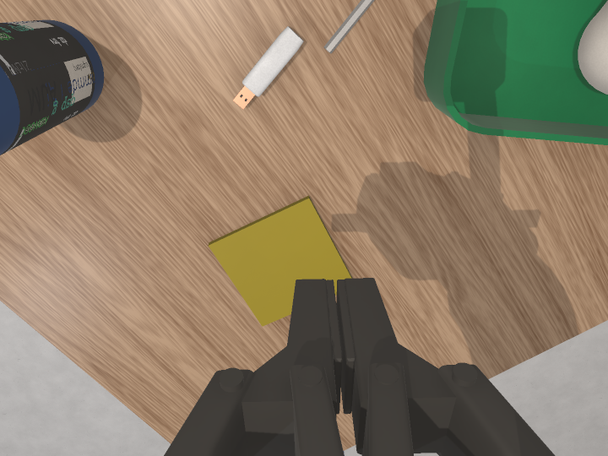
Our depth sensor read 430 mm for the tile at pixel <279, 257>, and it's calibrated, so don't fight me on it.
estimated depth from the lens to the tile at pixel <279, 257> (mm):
430
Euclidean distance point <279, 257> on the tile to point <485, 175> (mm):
196
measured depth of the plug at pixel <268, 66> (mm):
348
